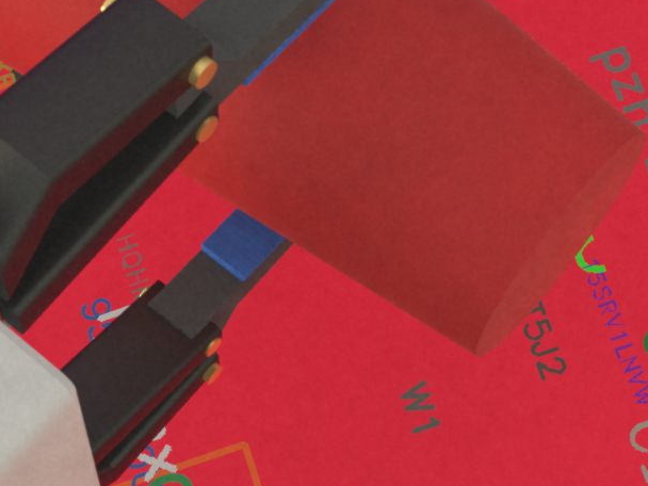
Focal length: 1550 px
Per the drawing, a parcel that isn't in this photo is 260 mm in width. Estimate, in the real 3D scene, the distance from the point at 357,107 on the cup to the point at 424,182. Straight line: 17 mm.
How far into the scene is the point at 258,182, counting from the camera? Estimated at 273 mm.
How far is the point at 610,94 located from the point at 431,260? Roughly 159 mm.
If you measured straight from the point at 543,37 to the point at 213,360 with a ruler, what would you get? Roughly 143 mm in a straight line.
